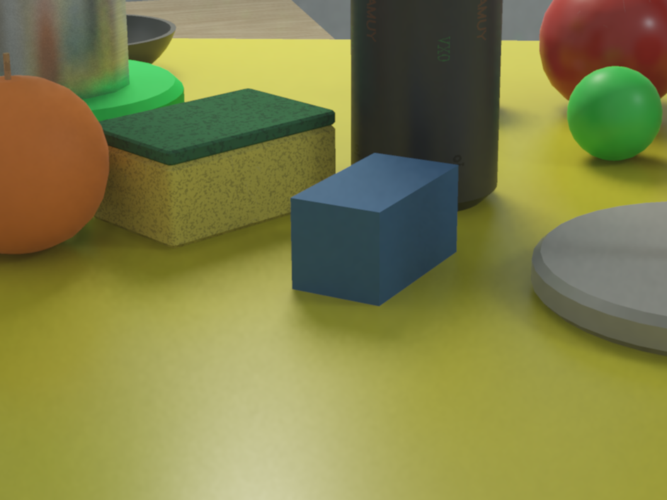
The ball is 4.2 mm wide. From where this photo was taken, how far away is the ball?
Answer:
about 70.8 cm
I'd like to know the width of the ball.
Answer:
It looks closer to 4.2 cm, so I'd double-check that 4.2 mm.
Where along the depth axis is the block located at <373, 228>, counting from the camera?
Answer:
about 56 cm
